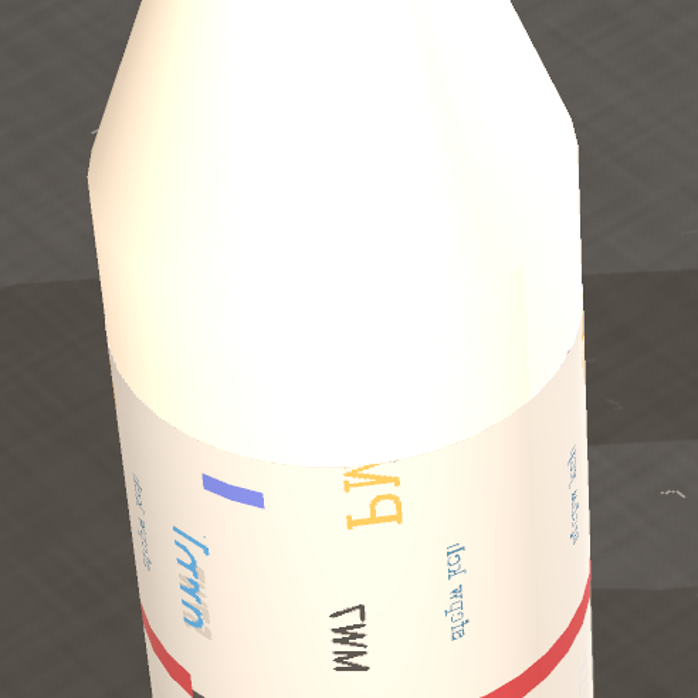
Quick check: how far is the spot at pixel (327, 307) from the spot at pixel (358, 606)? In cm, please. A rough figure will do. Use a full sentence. As the crow flies, the spot at pixel (327, 307) to the spot at pixel (358, 606) is 5 centimeters.
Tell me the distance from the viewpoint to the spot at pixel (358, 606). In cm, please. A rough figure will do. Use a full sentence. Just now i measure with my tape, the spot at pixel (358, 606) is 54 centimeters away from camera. Along the camera's viewing axis, the spot at pixel (358, 606) is 54 centimeters out.
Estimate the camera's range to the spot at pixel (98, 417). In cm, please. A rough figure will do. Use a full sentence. The z-distance from the camera to the spot at pixel (98, 417) is 70 centimeters.
